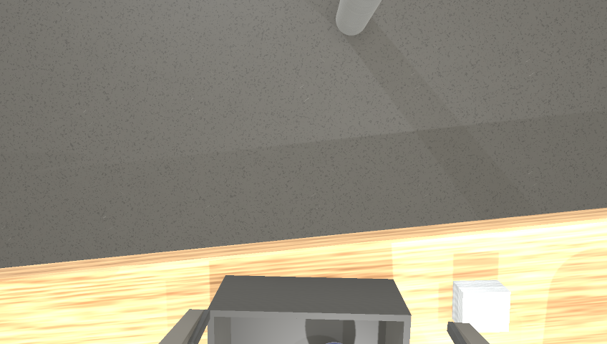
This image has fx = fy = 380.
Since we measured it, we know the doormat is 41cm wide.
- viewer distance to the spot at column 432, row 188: 117cm
